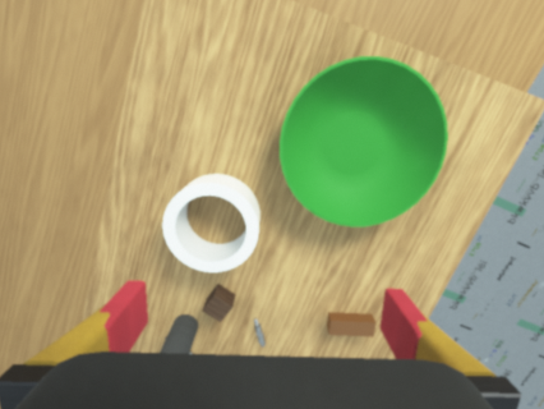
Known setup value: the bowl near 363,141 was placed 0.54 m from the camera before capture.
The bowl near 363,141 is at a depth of 0.54 m.
